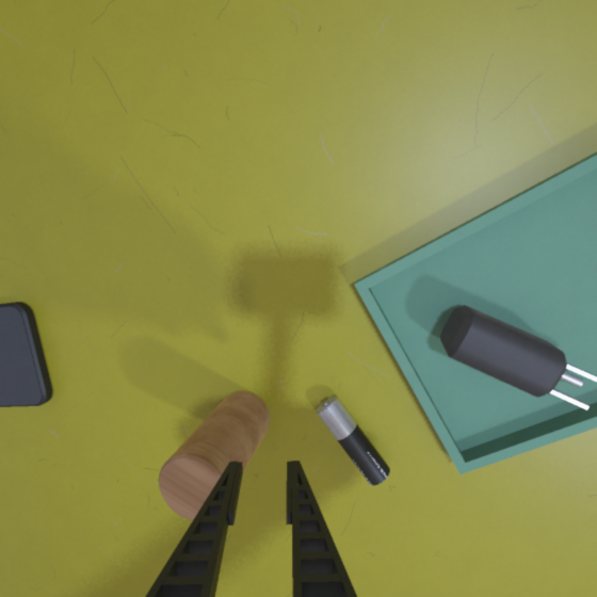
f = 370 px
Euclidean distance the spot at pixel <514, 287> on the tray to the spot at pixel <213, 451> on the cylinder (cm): 16
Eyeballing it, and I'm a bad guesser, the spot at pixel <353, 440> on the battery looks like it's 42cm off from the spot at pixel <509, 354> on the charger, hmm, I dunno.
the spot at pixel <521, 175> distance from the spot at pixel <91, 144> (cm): 23
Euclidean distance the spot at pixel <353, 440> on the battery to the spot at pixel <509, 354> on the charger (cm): 9
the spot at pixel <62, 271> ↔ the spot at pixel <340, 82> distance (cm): 20
